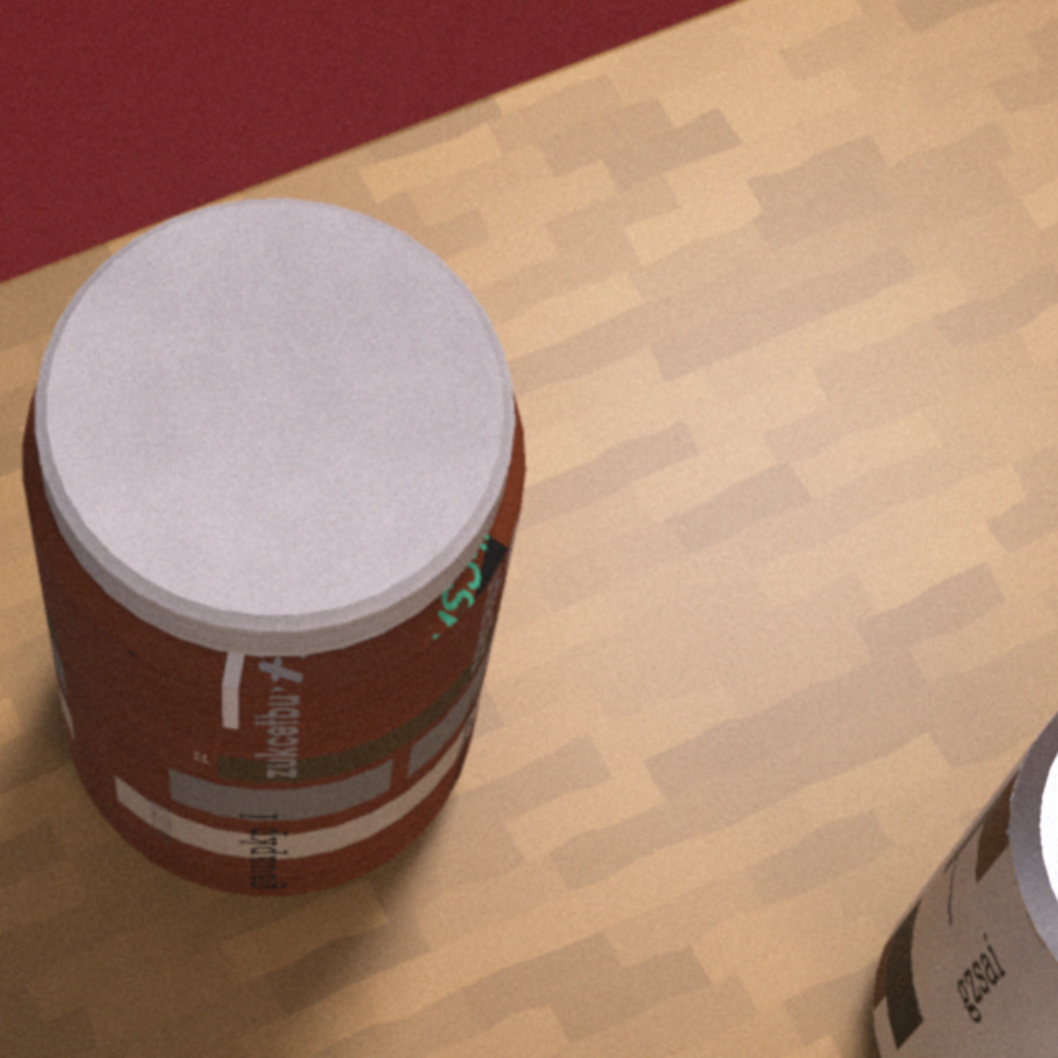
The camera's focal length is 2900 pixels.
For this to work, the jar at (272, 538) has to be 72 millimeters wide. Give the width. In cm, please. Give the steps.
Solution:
Distance ≈ 48.6 cm
Edges: (42, 587), (521, 504)
Size in pixels = √((521 - 42)² + (587 - 504)²) = 486 px
Real size = distance × size in pixels / focal length = 48.6 × 486 / 2900 = 8.1 cm
